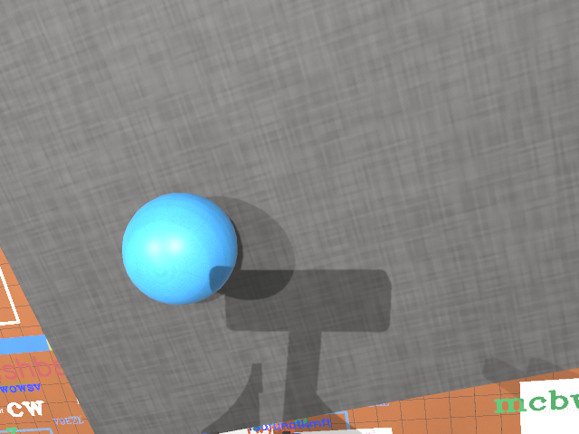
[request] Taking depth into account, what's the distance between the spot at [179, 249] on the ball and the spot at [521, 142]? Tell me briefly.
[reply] Looks like 6.9 inches.
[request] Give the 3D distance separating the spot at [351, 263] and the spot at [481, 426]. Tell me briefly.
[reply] ~5.2 inches
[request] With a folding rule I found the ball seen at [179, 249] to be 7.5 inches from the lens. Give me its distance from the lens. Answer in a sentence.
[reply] The stated value is 7.5 inches.
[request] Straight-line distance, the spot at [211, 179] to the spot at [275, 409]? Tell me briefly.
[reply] Straight line: 6 inches.
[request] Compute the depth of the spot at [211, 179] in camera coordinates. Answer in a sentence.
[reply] That's 9.3 inches.
